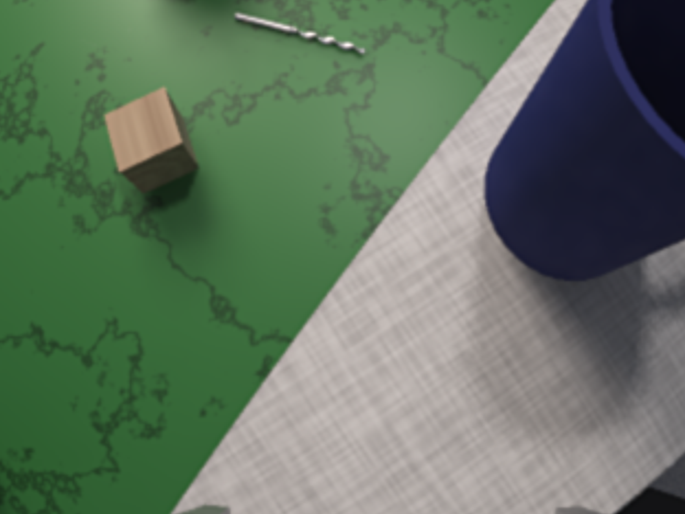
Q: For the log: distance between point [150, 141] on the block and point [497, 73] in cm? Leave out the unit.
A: 13.7
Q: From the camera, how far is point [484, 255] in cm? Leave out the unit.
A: 19.9
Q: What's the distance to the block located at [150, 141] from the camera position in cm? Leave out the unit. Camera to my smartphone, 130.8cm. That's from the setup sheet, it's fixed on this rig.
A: 18.4
